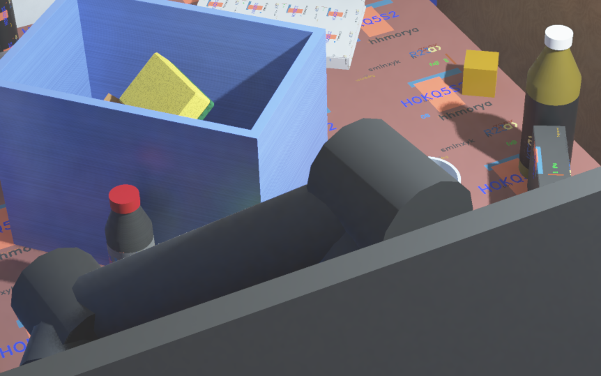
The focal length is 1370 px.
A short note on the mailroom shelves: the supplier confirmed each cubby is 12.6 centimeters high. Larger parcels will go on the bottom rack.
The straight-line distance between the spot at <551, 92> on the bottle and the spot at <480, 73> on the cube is 20.7 centimeters.
